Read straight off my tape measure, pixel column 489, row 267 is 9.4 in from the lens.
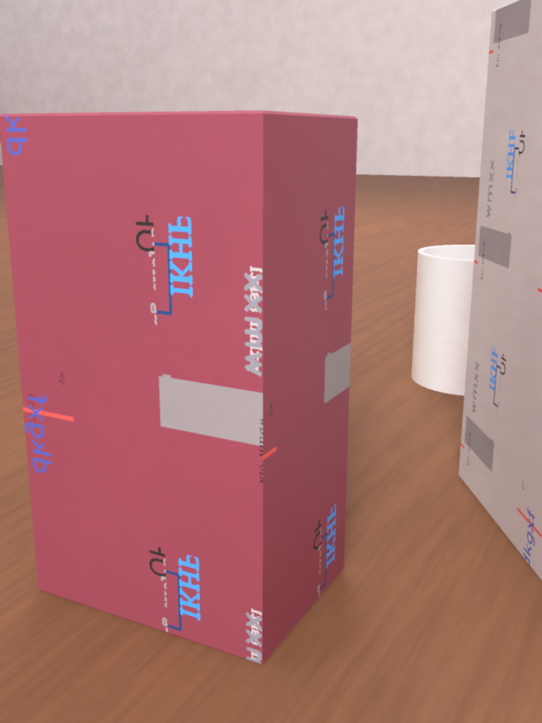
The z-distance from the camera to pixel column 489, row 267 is 9.4 in.
